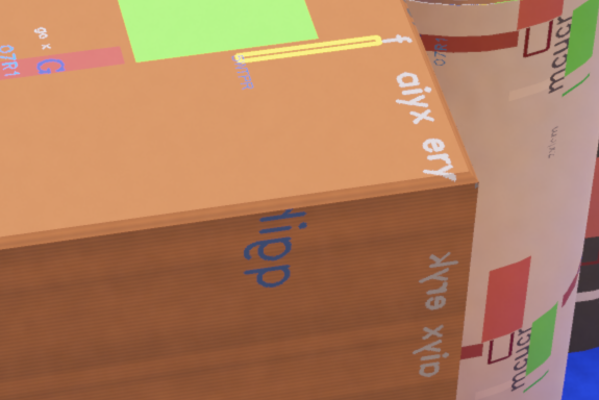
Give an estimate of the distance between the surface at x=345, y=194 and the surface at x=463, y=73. 5.8 in
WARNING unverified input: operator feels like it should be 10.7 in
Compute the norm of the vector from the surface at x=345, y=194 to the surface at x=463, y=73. 5.8 in
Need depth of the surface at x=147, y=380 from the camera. 10.7 in
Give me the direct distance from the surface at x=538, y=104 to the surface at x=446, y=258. 5.8 in
